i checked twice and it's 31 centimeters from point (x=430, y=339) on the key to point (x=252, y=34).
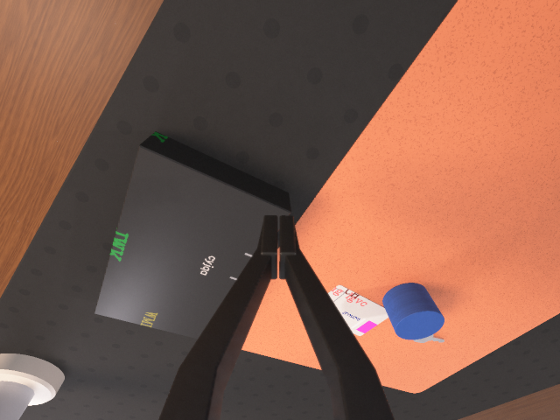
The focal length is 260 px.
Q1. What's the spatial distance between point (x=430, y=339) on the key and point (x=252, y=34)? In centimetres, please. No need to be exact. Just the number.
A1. 31

